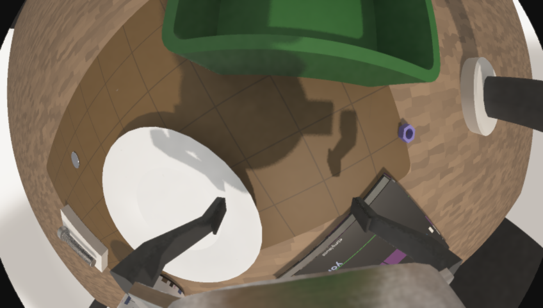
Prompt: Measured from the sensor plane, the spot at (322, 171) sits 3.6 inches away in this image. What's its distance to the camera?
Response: No need to estimate: it's 3.6 inches.

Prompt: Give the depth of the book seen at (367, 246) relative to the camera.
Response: The depth is 3.8 inches.

